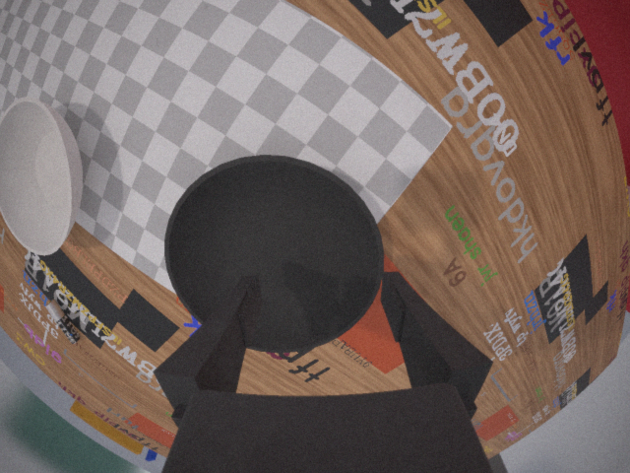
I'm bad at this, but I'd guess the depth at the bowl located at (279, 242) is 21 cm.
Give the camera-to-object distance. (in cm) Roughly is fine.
around 17 cm
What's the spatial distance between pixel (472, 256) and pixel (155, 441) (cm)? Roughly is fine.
around 50 cm
